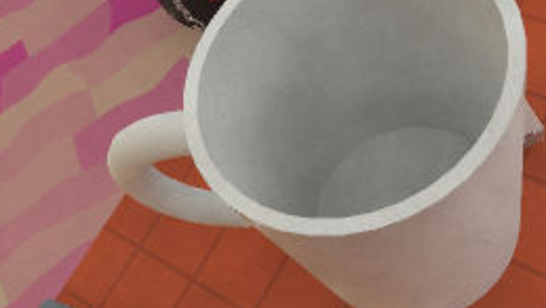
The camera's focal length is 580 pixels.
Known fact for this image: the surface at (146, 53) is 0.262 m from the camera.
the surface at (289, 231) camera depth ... 0.104 m
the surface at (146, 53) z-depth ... 0.262 m
